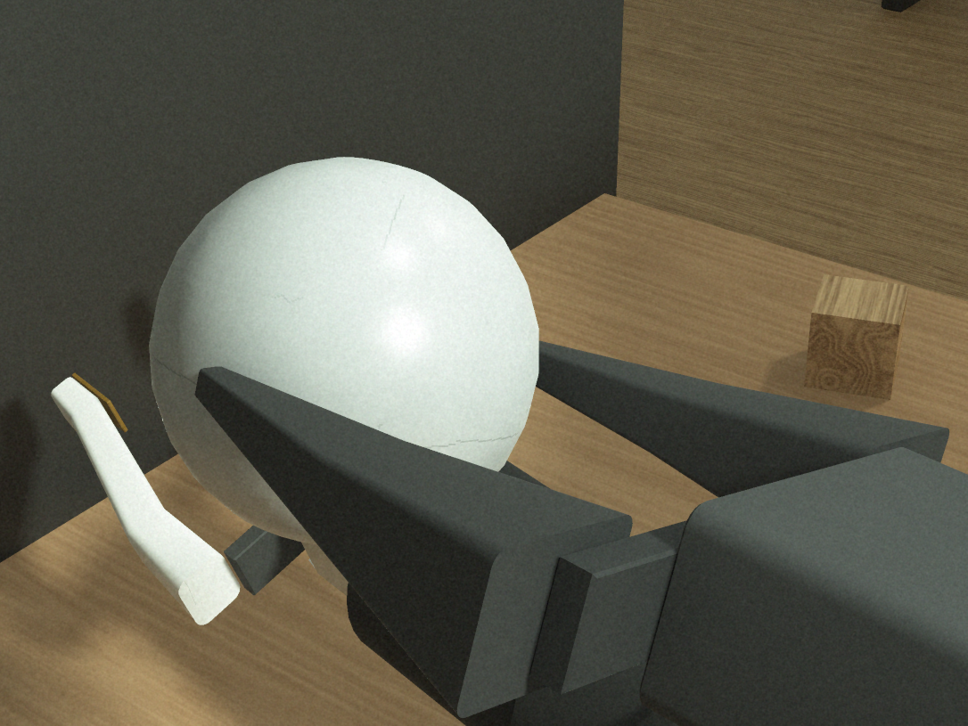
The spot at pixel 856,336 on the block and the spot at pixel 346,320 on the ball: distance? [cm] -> 53.4 cm
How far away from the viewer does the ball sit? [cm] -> 27.5 cm
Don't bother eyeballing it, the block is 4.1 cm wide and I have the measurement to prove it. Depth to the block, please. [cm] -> 81.8 cm
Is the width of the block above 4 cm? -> yes
